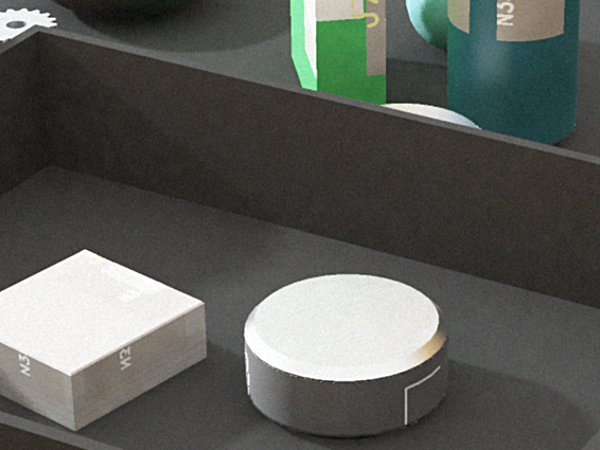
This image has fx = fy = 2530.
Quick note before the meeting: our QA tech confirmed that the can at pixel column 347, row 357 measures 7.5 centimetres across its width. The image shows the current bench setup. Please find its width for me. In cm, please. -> 7.5 cm
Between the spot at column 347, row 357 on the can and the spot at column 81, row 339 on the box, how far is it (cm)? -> ~10.2 cm
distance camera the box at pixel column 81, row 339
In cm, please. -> ~94.4 cm
